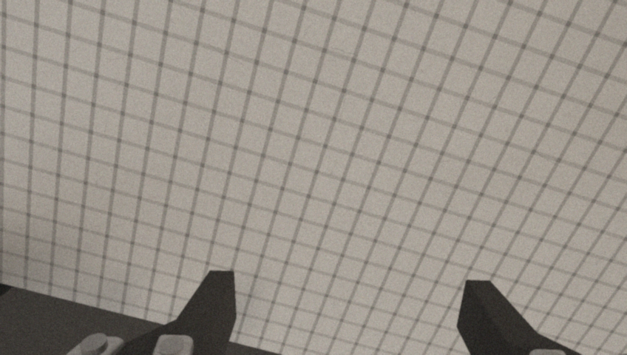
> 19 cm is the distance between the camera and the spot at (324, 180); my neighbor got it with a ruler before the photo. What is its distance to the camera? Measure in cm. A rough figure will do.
19 cm
